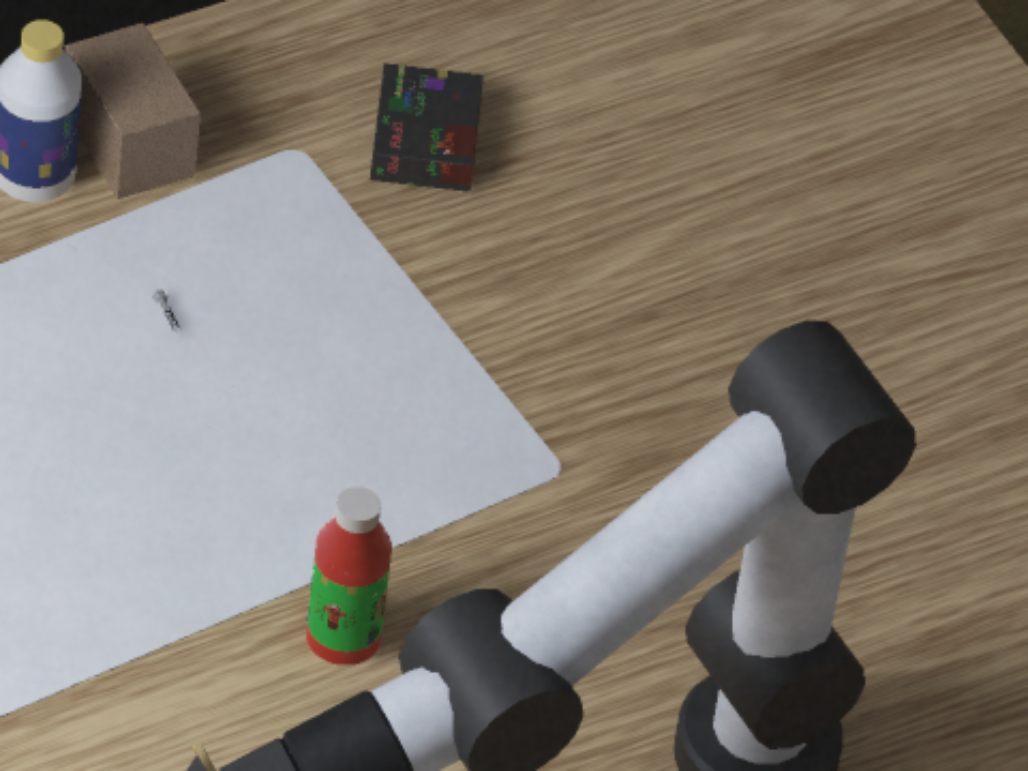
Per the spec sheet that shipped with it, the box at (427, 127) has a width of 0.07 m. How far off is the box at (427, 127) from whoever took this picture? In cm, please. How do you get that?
Real size ≈ 7.0 cm (your figure)
Edges: (378, 121), (476, 133)
Size in the image = √((476 − 378)² + (133 − 121)²) = 99 px
Focal length ≈ 6580 px
Depth = focal length × real size ÷ size in the image = 6580 × 7.0 ÷ 99 = 465.3 cm
